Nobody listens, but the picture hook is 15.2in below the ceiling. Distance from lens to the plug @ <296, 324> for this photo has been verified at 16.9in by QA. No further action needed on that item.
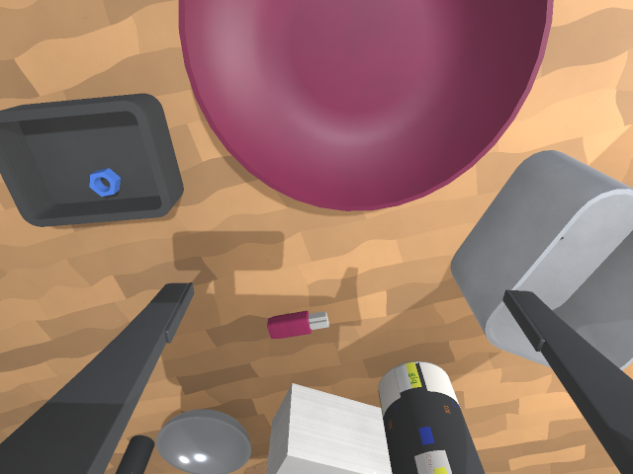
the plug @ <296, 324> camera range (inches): 16.9
